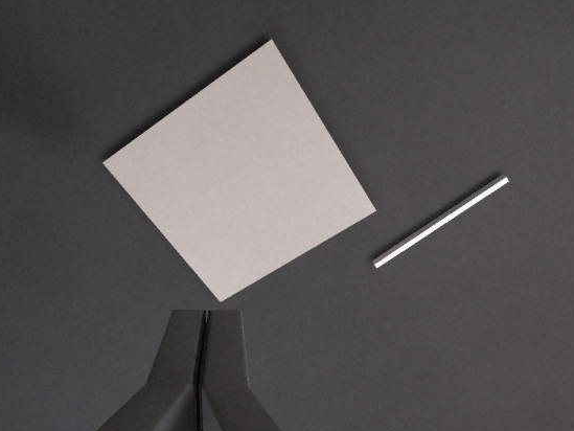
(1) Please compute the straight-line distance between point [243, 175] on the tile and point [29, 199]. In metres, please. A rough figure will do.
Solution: about 0.11 m
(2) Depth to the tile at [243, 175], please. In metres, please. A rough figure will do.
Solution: about 0.2 m
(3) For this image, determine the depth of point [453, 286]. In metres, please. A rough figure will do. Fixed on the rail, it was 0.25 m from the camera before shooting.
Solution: 0.25 m
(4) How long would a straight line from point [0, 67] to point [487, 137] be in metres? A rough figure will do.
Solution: about 0.24 m
